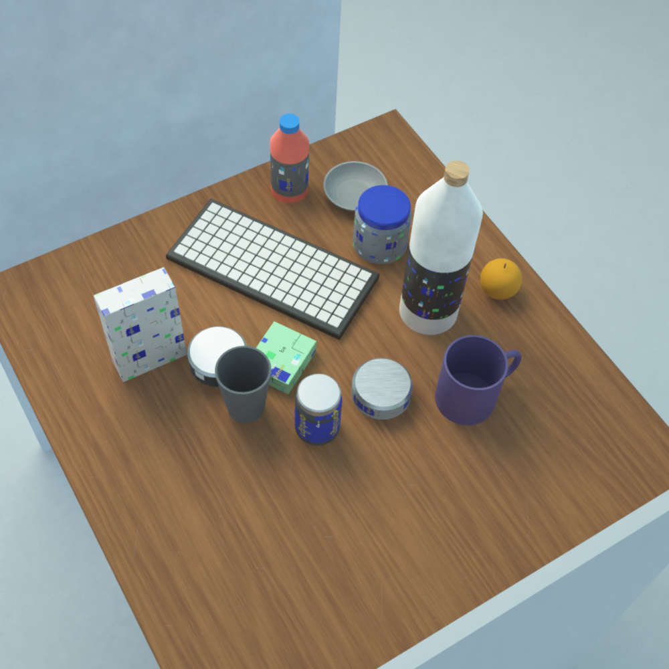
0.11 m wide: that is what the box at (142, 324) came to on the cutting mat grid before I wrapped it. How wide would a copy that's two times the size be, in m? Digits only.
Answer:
0.22
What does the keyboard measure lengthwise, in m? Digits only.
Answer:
0.32
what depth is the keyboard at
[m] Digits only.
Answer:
1.61
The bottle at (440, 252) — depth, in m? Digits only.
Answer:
1.4
